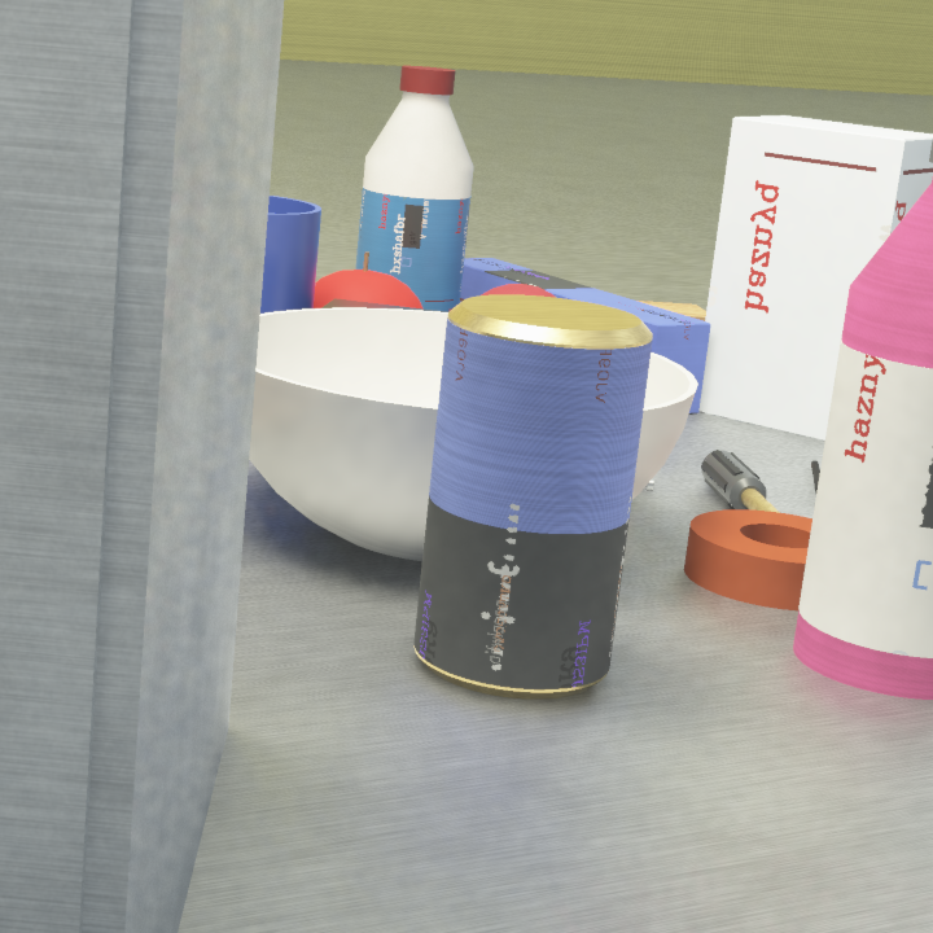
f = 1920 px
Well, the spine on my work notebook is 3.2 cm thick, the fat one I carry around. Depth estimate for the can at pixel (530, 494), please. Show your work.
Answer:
Real size: about 13.1 cm
Edge pixels: (502, 696), (553, 298)
Apparent size = sqrt((553 - 502)^2 + (696 - 298)^2) = 401 px
Depth = focal length * real size / apparent size = 1920 * 13.1 / 401 = 62.7 cm
